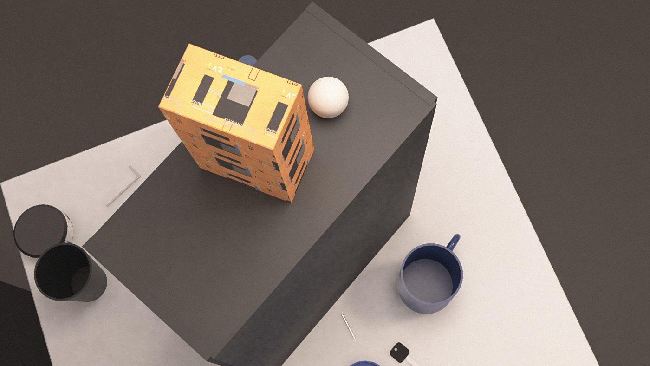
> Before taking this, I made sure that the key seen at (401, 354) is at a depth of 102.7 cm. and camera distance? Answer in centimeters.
102.7 cm.
